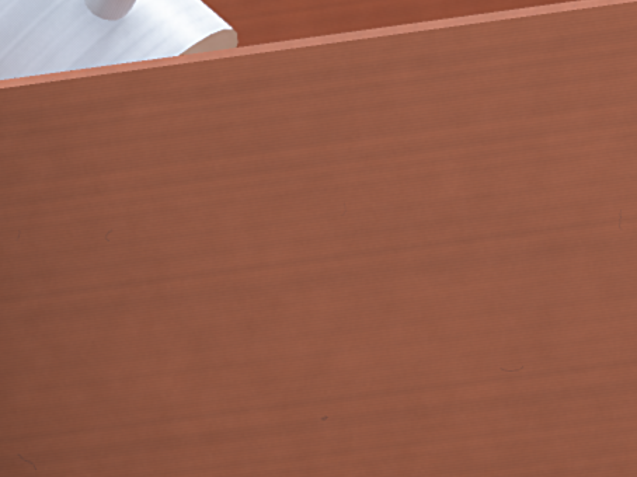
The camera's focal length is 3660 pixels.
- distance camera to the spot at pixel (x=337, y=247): 65.3 centimeters
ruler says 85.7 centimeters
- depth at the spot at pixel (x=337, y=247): 85.7 centimeters
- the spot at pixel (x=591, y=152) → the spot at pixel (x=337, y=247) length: 6.4 centimeters
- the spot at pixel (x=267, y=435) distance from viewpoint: 87 centimeters
